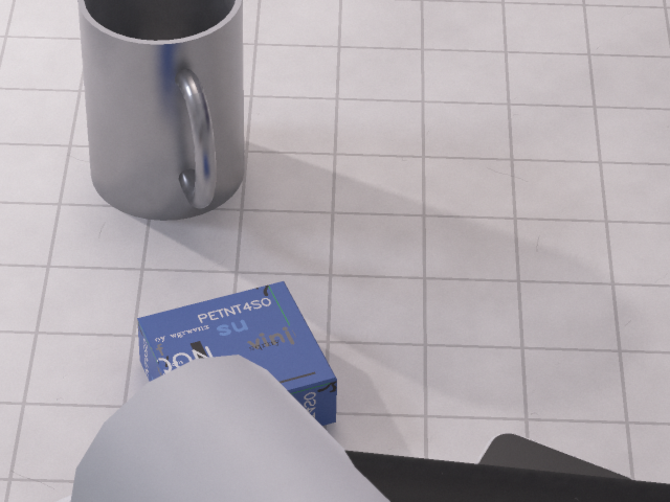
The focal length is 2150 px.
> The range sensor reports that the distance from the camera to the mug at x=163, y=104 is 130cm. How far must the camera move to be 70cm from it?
That would be 60cm.
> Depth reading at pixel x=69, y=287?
The depth is 131.7cm.
